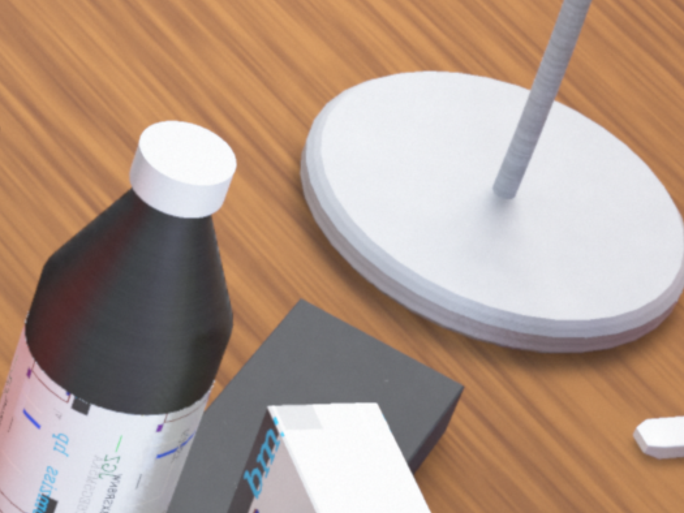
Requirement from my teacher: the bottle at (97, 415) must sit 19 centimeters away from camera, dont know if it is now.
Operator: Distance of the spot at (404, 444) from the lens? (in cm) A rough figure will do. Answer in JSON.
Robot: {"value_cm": 119}
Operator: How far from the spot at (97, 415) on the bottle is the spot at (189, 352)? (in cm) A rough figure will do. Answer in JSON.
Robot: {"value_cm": 4}
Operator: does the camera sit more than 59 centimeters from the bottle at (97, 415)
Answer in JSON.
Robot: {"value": true}
